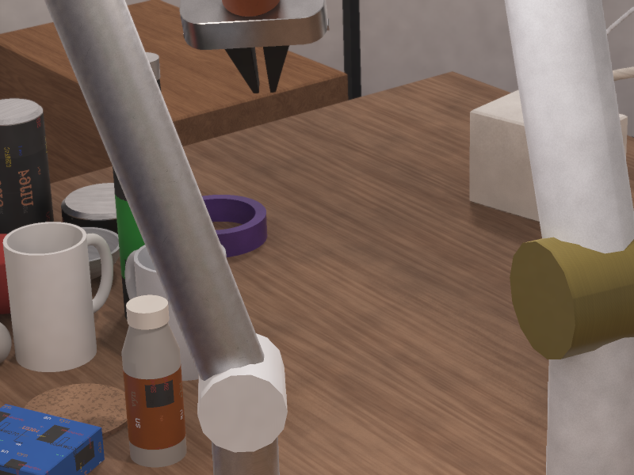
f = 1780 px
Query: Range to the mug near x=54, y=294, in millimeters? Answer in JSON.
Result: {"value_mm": 1421}
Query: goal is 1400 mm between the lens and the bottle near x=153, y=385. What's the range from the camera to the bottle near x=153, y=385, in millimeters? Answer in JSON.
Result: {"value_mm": 1279}
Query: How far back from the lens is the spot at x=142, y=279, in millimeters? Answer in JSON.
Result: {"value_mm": 1407}
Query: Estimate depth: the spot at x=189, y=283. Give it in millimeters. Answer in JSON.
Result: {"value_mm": 1111}
